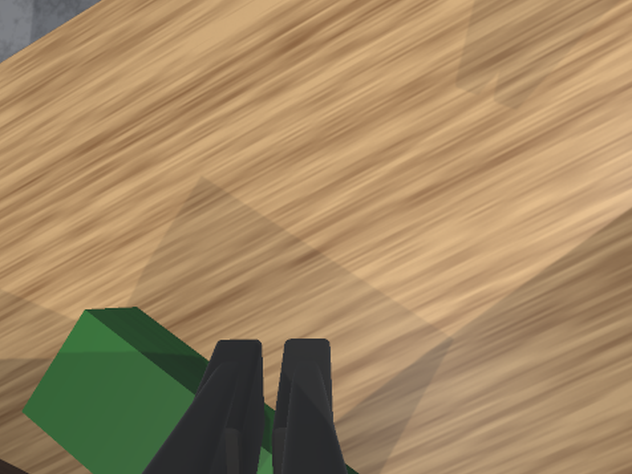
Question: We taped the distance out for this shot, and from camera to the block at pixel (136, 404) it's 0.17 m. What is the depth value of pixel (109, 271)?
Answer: That's 0.21 m.

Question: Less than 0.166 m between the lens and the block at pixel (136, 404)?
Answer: no

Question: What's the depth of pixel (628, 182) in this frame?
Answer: Depth: 0.169 m.

